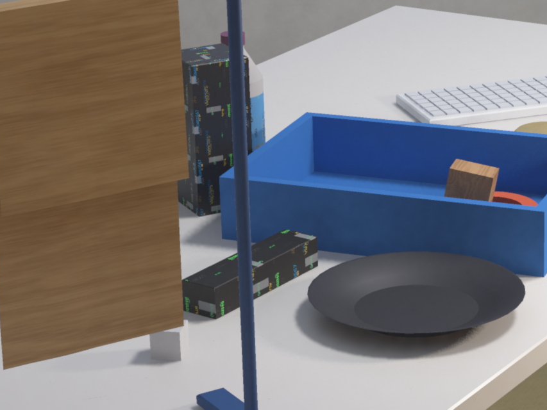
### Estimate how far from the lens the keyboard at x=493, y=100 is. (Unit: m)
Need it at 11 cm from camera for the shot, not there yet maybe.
2.77

